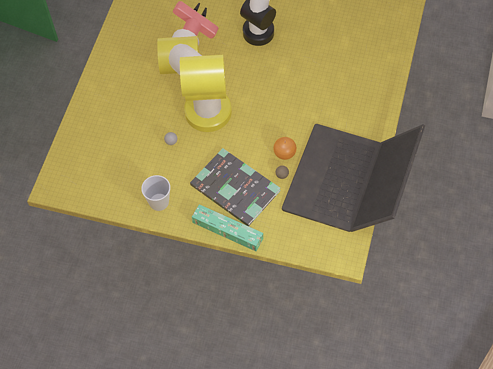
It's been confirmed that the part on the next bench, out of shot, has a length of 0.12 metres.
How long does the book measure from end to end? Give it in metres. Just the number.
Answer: 0.22
